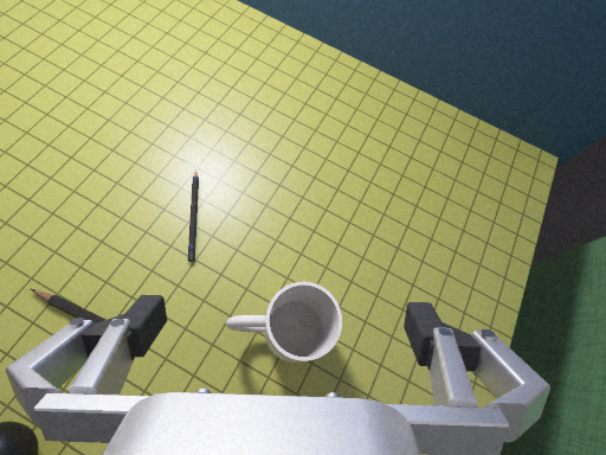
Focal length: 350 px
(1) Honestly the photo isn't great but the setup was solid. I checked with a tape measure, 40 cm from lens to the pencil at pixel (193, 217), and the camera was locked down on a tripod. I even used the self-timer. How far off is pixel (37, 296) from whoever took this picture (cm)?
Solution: 35.6 cm
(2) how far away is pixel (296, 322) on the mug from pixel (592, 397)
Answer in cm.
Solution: 44.5 cm
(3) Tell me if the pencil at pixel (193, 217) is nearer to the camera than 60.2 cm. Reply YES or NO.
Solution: YES
